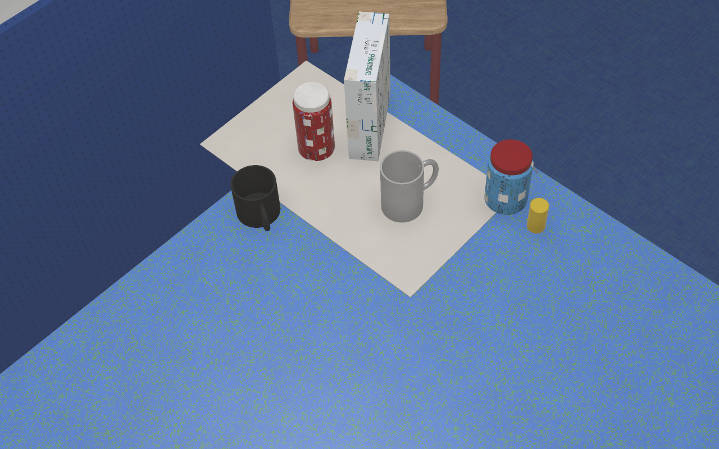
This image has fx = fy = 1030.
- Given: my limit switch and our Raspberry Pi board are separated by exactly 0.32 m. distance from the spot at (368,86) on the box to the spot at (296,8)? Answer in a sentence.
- A string stretched from the spot at (368,86) on the box to the spot at (296,8) would measure 1.19 m.
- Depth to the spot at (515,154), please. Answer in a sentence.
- The spot at (515,154) sits 1.76 m from the camera.
